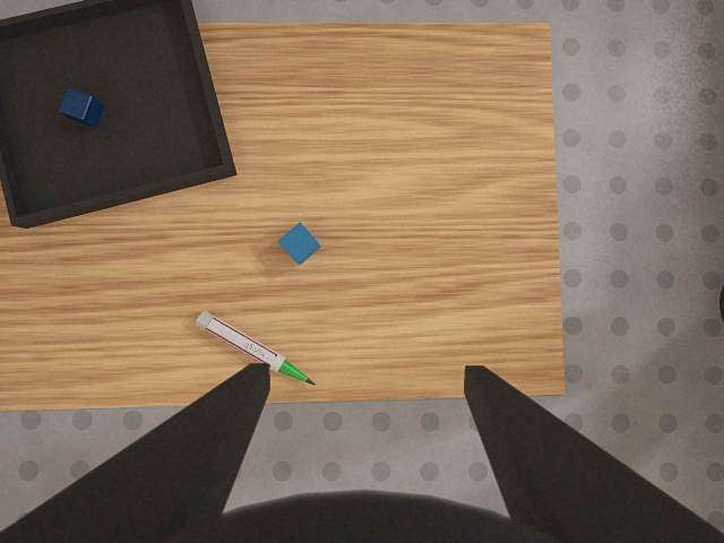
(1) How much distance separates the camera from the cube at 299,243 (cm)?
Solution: 41.6 centimetres or so.
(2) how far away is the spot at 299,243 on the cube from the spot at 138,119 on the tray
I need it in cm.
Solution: Close to 20.3 centimetres.
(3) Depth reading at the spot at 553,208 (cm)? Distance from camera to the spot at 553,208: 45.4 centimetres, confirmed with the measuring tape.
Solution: The camera is 45.4 centimetres from the spot at 553,208.
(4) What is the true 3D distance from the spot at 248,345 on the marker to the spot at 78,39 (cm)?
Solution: It comes to 34.3 centimetres.
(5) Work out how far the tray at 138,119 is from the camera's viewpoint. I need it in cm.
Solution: That's 44.1 centimetres.
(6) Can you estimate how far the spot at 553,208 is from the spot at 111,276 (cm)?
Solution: It comes to 43.9 centimetres.
